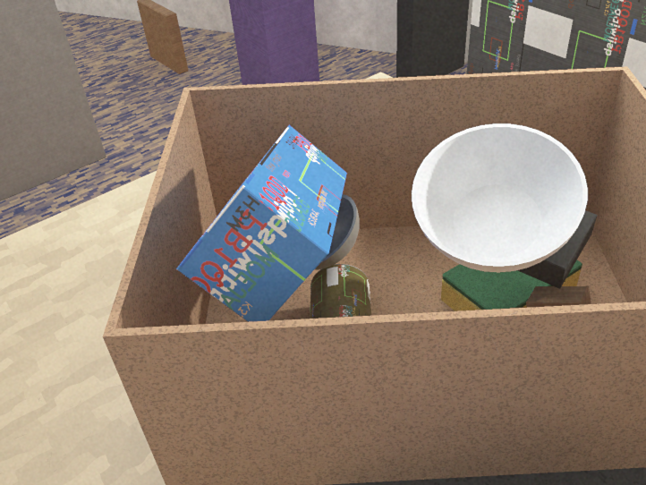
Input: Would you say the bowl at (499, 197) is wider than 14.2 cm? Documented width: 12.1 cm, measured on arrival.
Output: No
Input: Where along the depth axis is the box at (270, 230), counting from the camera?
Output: About 39.7 cm
